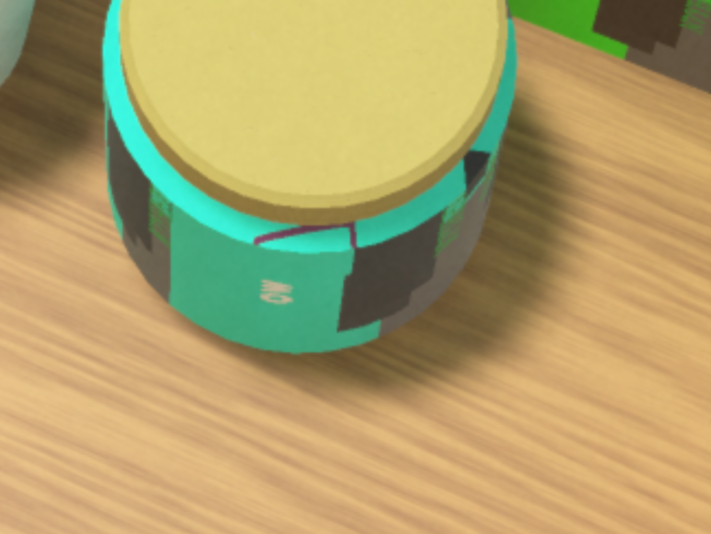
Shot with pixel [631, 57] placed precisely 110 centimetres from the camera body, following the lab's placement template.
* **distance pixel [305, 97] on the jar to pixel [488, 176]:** 6 centimetres
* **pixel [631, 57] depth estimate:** 110 centimetres
